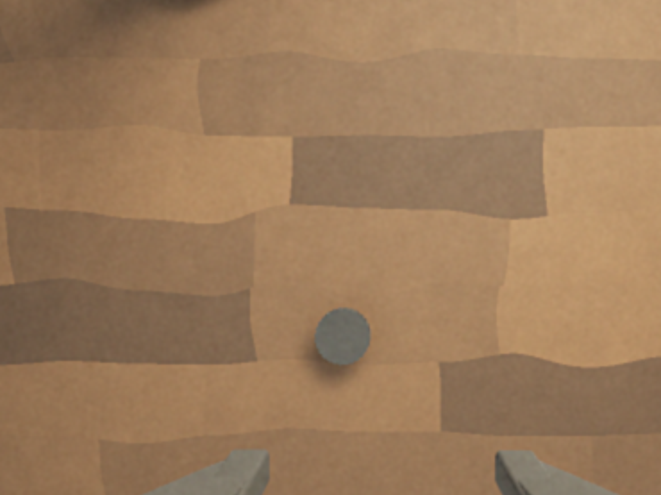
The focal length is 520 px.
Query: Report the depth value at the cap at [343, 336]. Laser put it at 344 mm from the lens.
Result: 344 mm
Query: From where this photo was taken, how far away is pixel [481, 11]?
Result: 348 mm
